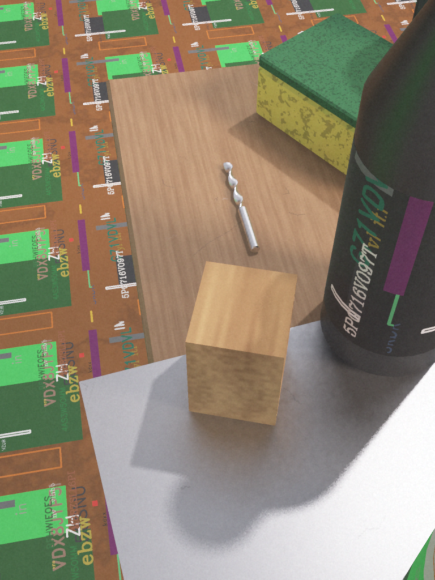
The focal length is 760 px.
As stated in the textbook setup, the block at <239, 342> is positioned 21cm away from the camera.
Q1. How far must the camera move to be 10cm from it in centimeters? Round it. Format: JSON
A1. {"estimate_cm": 11}

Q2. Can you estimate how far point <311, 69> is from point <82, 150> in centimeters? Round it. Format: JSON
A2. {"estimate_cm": 77}

